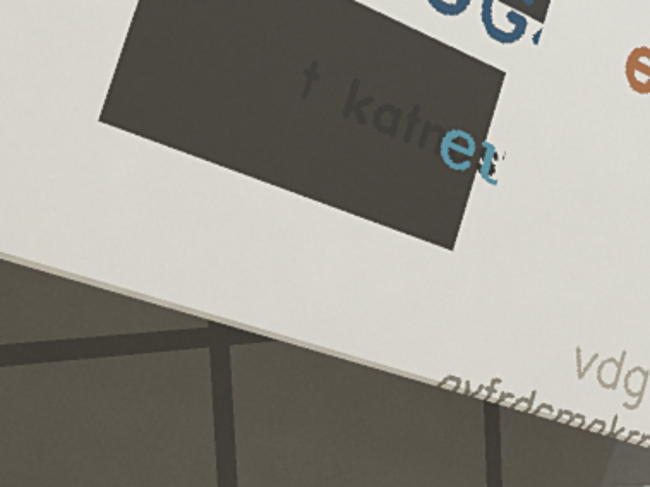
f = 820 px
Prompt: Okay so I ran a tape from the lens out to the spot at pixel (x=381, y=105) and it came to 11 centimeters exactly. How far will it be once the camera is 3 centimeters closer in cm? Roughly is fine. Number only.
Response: 8

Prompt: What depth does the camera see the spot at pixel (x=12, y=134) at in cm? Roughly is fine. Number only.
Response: 10

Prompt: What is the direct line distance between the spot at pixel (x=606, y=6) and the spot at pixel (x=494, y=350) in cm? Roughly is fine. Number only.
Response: 5

